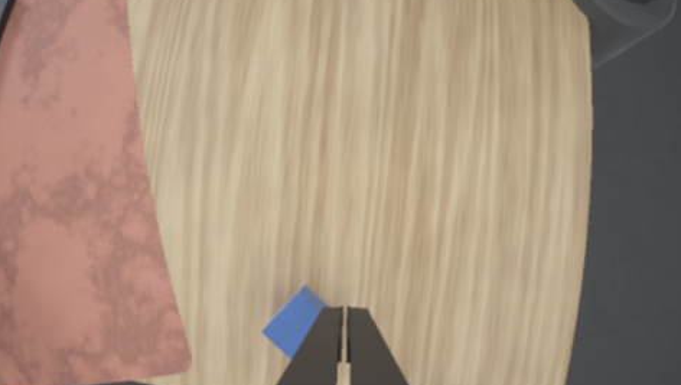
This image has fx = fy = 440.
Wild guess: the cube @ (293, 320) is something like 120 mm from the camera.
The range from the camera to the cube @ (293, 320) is 210 mm.
